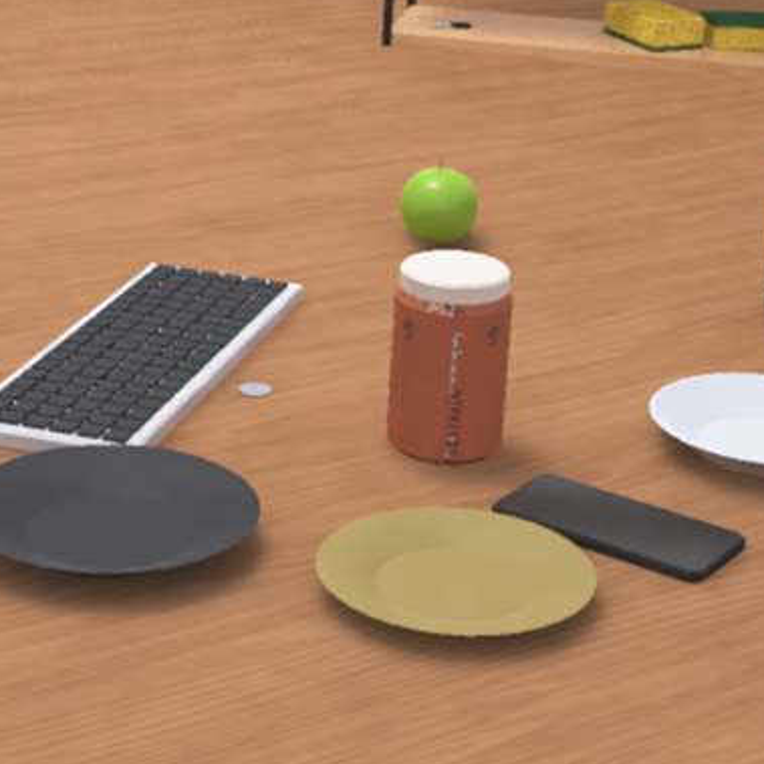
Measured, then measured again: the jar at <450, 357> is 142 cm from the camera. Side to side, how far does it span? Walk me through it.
Depth: about 142.0 cm, as given
Edge pixels: (392, 353), (506, 362)
Apparent span = sqrt((506 - 392)^2 + (362 - 353)^2) = 114 px
Focal length: about 2160 px
Actual span = depth * apparent span / focal length = 142.0 * 114 / 2160 = 7.5 cm
